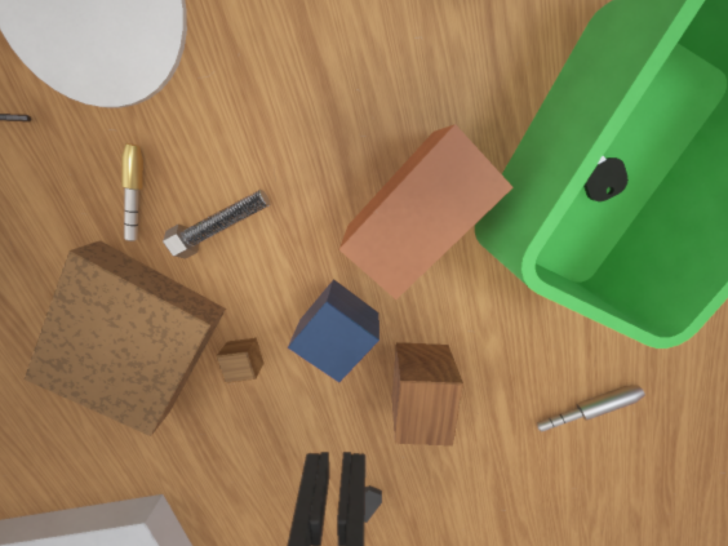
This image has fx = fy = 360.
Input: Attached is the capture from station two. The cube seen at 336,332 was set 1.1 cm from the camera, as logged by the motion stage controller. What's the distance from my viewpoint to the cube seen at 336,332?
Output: About 18.7 cm, going by the photo. Is 1.1 cm a typo?
